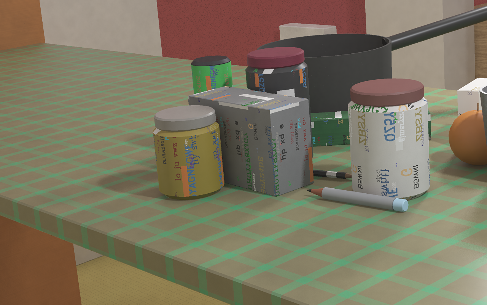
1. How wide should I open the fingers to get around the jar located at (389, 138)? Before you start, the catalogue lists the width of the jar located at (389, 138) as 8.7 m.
I think there's been a mix-up: it looks like 8.7 centimetres, not 8.7 m.
